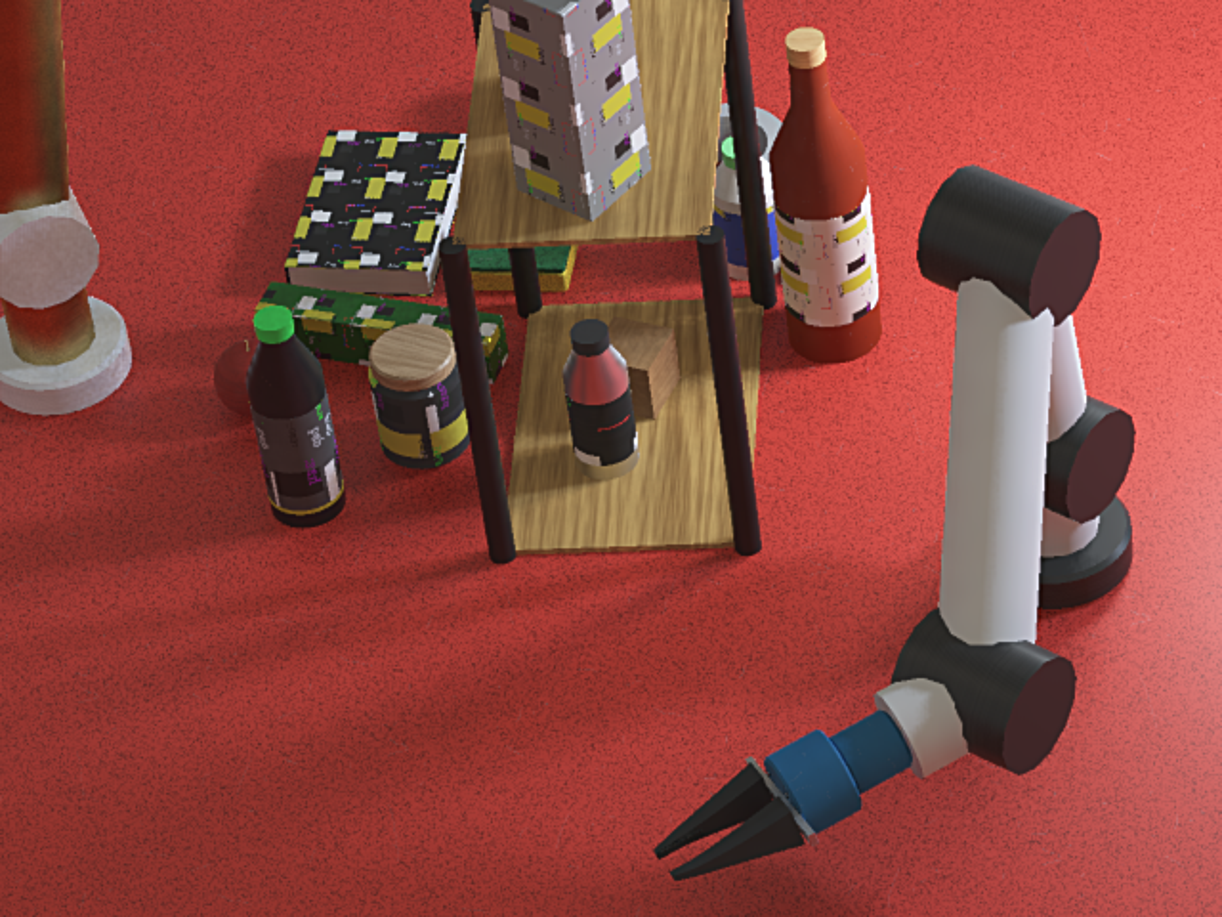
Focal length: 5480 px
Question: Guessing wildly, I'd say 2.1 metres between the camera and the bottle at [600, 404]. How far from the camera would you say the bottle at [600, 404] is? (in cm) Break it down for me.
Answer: True size ≈ 4.9 cm
Edge pixels: (568, 403), (630, 394)
Apparent size = √((630 − 568)² + (403 − 394)²) = 63 px
Depth = focal length × true size / apparent size = 5480 × 4.9 / 63 = 426.2 cm
